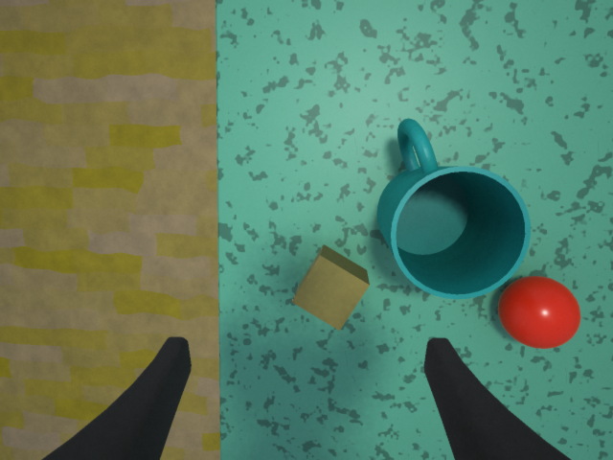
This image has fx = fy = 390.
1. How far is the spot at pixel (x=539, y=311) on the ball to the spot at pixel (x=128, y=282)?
42.1 inches.
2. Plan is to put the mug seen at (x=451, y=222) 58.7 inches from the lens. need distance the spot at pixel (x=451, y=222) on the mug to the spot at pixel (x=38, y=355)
51.8 inches.
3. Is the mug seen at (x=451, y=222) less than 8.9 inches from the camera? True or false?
False.
